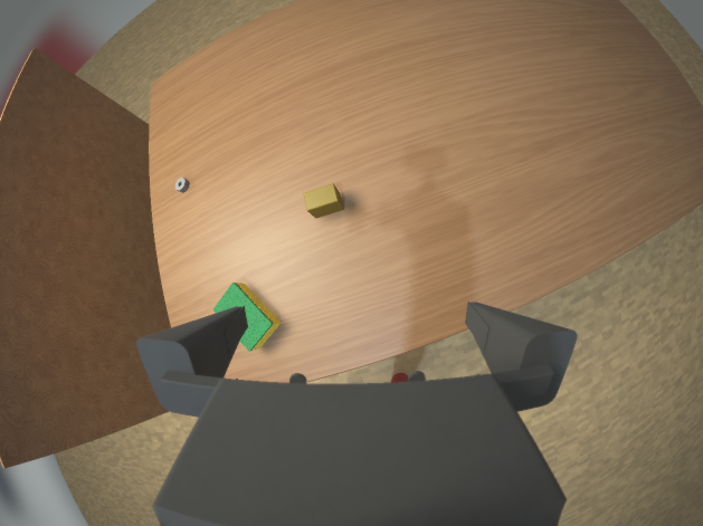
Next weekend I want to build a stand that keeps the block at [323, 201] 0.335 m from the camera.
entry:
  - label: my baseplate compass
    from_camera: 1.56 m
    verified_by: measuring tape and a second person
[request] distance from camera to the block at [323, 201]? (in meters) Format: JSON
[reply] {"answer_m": 0.426}
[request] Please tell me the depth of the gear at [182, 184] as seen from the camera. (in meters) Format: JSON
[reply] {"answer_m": 0.521}
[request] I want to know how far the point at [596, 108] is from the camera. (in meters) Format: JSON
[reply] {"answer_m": 0.4}
